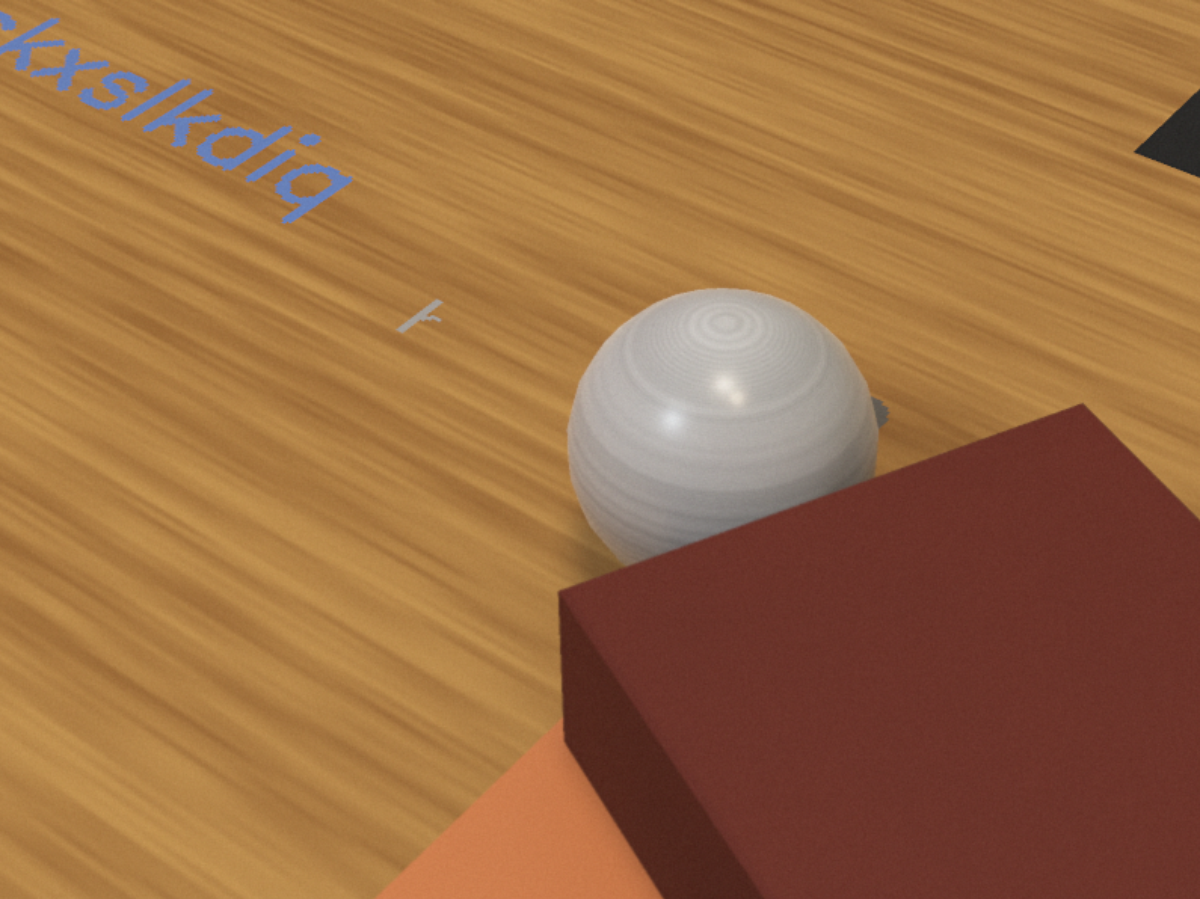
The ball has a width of 37 mm.
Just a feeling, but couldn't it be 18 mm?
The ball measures 37 mm across.
